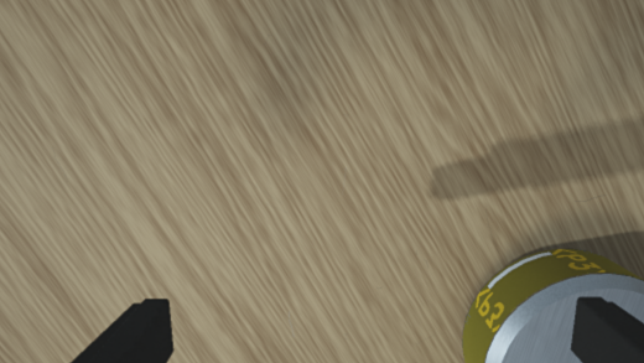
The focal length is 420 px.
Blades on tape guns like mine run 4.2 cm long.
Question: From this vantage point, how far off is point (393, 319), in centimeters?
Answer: 19.3

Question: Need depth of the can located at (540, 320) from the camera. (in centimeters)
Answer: 15.3

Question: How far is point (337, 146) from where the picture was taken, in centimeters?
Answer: 17.7

